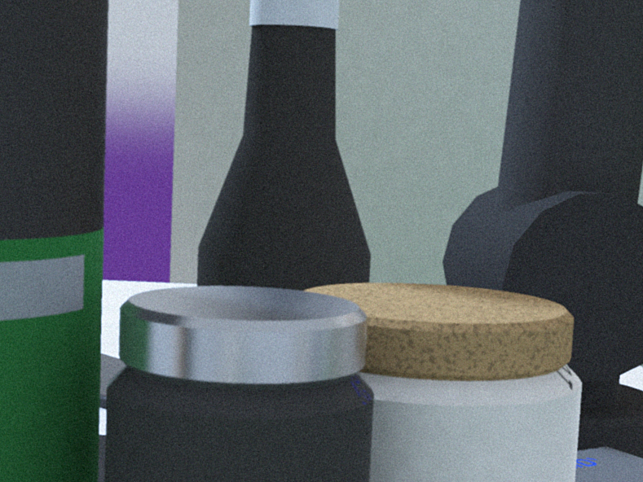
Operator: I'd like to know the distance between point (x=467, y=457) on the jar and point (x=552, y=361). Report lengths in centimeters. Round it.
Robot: 4 centimeters
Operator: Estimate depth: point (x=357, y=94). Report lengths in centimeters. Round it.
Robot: 484 centimeters
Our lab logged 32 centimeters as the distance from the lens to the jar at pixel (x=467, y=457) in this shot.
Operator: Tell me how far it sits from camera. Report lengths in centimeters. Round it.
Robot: 32 centimeters
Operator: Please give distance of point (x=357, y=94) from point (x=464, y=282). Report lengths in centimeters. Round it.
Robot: 411 centimeters
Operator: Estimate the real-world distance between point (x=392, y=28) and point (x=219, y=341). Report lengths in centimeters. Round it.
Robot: 444 centimeters
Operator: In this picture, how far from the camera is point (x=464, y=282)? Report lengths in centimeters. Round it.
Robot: 72 centimeters
